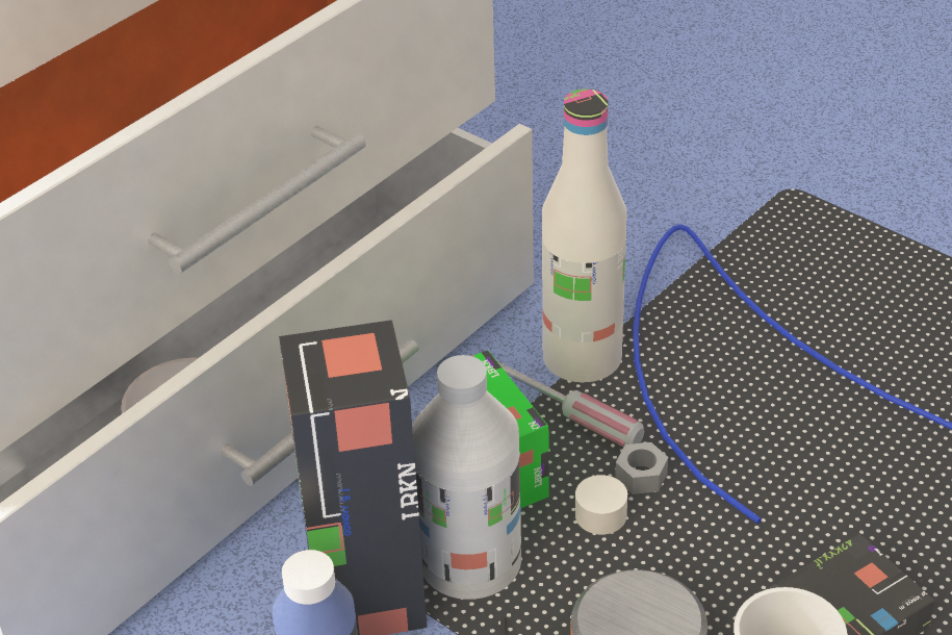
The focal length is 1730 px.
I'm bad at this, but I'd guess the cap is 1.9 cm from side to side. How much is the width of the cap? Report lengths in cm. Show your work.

Depth ≈ 116.8 cm
Opposite edges: (575, 504), (626, 504)
Size in the image = 626 - 575 = 51 px
Real size = depth × size in the image / focal length = 116.8 × 51 / 1730 = 3.4 cm
